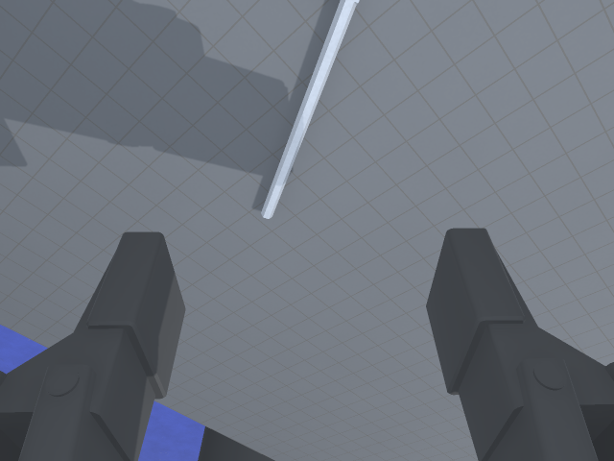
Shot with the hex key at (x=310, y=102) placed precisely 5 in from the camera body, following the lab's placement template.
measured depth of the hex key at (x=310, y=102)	5 in
